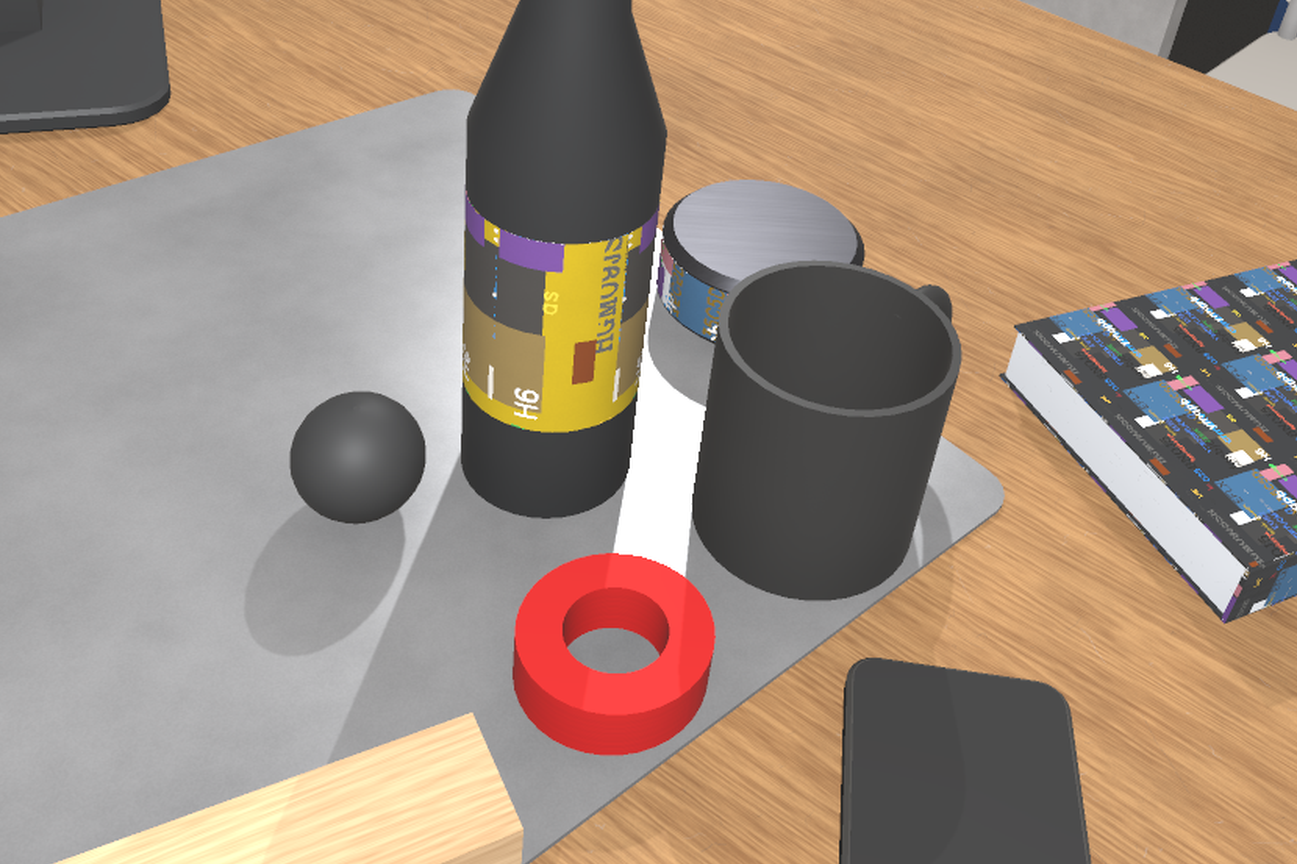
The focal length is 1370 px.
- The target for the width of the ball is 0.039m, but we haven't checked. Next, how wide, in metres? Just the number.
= 0.042
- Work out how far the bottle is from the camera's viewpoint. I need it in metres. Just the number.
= 0.39
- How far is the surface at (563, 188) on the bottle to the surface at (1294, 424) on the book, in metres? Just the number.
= 0.306
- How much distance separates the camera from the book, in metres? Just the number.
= 0.526
